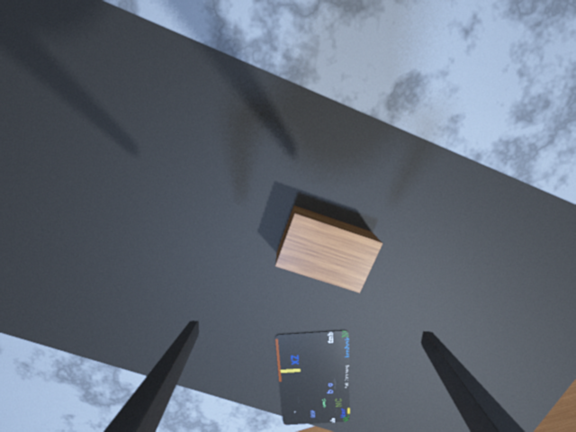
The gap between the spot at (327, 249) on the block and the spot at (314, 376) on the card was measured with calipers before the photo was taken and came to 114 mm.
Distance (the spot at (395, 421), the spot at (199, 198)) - 235 mm.
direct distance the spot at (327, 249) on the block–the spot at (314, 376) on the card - 114 mm.
